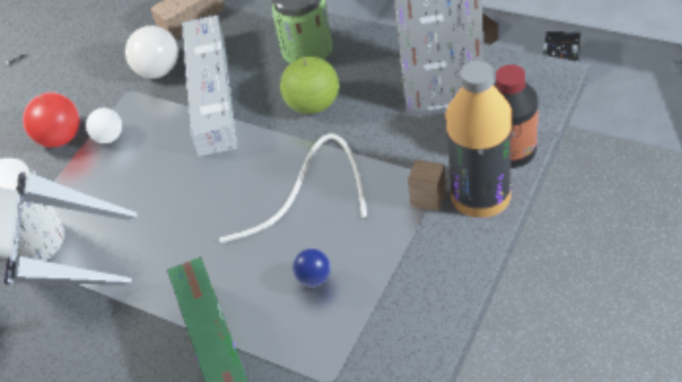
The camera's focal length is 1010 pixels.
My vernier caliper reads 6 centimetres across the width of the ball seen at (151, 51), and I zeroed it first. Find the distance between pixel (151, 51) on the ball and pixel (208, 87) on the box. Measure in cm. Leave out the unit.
9
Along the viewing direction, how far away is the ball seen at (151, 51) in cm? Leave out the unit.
120
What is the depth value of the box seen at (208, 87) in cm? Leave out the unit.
116
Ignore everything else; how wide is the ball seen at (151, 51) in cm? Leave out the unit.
6
